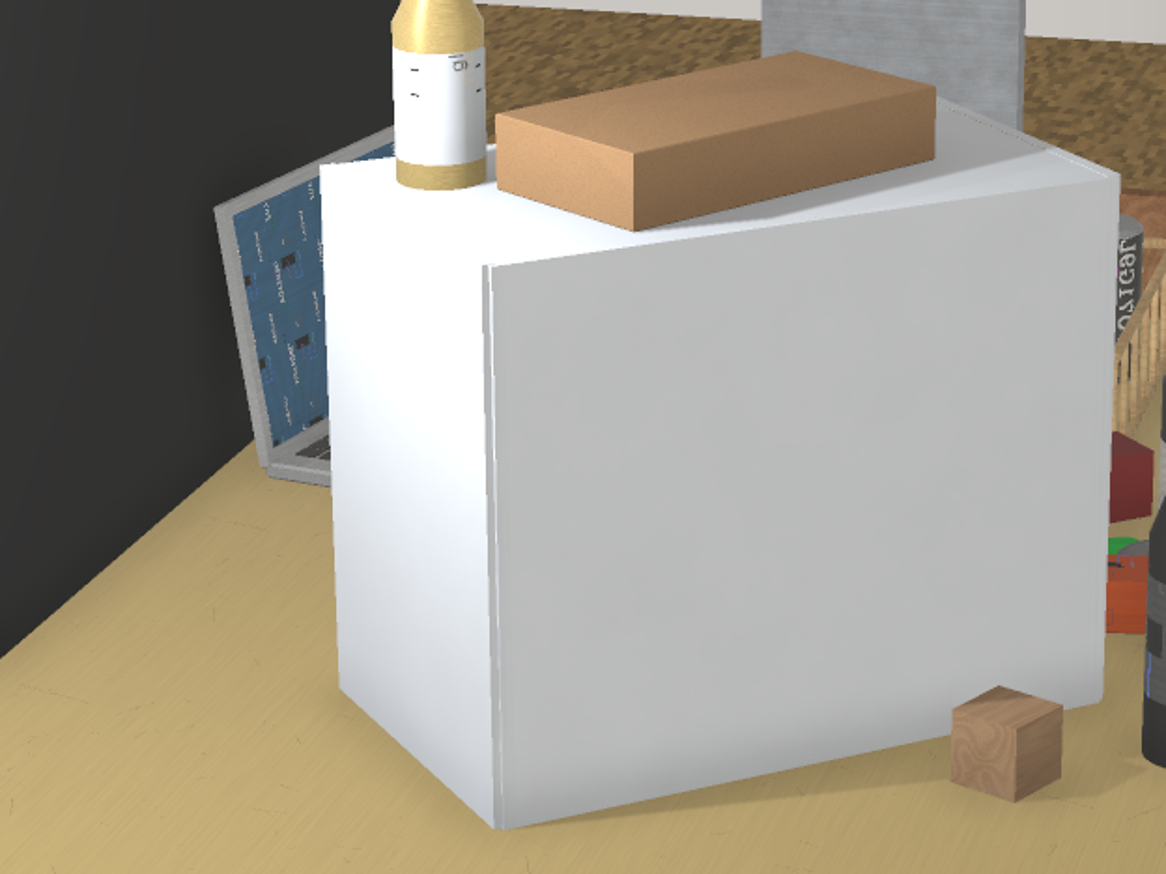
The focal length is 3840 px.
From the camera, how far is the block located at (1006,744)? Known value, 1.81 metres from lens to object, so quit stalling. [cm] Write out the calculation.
Depth ~ 181.0 cm, as given
Answer: 181.0 cm
